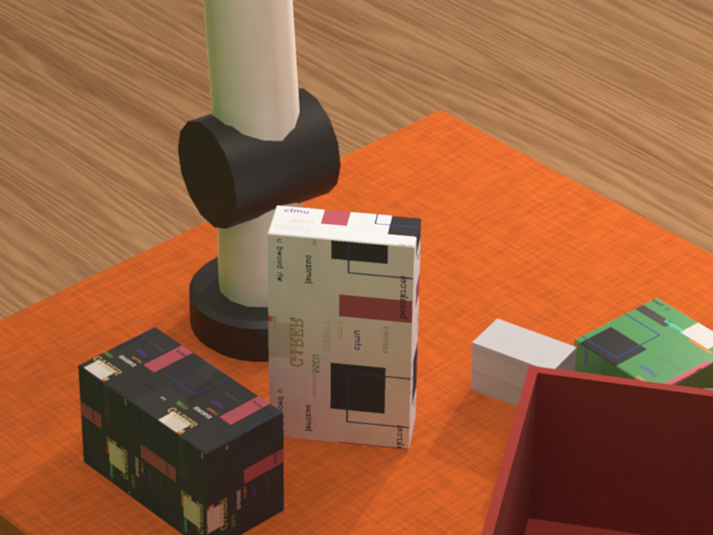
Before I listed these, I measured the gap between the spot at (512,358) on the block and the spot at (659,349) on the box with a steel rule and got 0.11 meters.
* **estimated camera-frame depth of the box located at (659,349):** 1.88 meters
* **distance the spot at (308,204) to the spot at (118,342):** 0.23 meters
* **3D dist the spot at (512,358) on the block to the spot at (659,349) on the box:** 0.11 meters
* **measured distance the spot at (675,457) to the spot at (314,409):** 0.26 meters
